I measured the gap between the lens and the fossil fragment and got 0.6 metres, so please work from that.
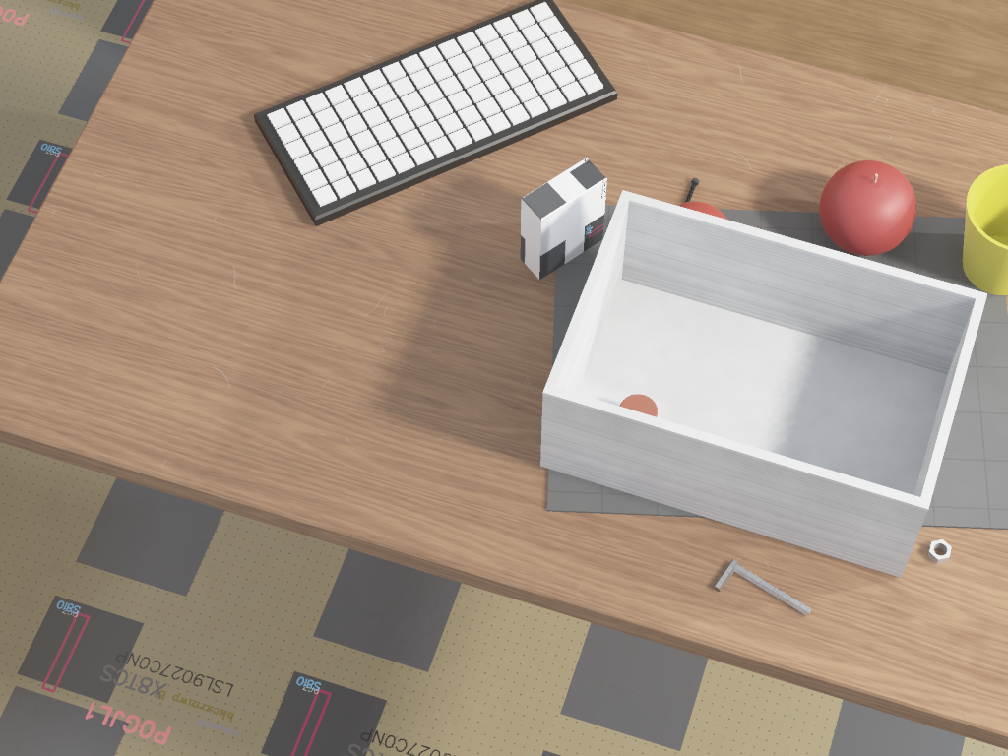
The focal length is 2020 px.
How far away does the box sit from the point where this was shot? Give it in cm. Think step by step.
True size ≈ 8.5 cm
Endpoints: (521, 245), (605, 190)
Apparent size = sqrt((605 - 521)^2 + (245 - 190)^2) = 100 px
Depth = focal length * true size / apparent size = 2020 * 8.5 / 100 = 171.7 cm
